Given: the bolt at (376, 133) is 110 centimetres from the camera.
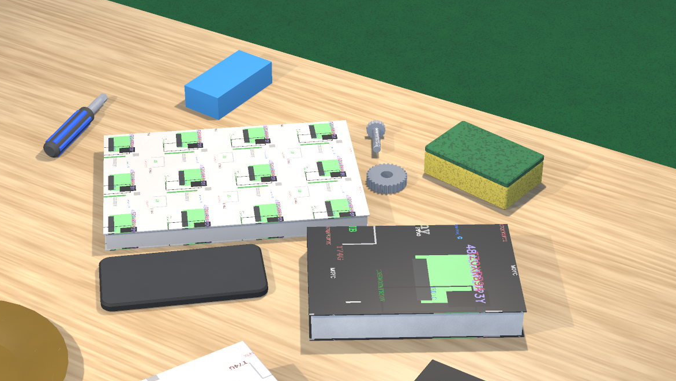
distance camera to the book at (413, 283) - 93 centimetres
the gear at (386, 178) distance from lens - 106 centimetres
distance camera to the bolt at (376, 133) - 110 centimetres
